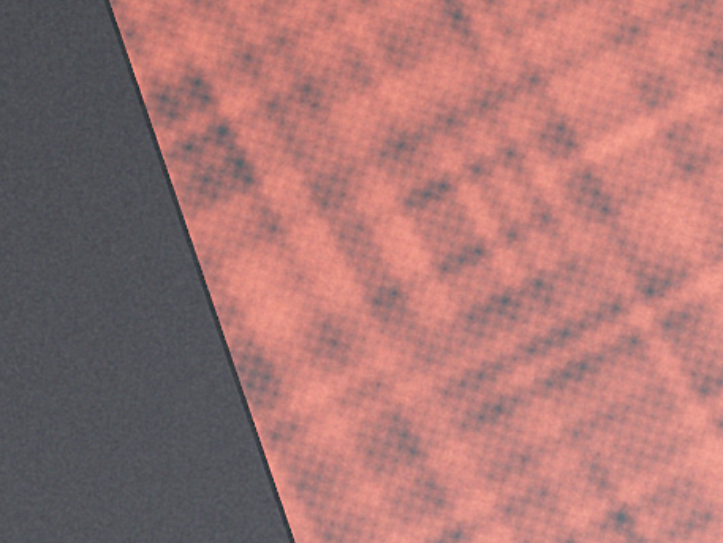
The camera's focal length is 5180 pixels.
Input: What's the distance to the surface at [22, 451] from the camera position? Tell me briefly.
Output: Measured from the camera, the surface at [22, 451] is 0.519 m away.
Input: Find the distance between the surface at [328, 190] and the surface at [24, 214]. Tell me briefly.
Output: A string stretched from the surface at [328, 190] to the surface at [24, 214] would measure 0.064 m.
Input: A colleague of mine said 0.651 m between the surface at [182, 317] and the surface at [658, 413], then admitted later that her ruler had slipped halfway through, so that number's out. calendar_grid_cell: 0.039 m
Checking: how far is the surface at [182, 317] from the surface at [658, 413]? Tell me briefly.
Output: As the crow flies, the surface at [182, 317] to the surface at [658, 413] is 0.074 m.
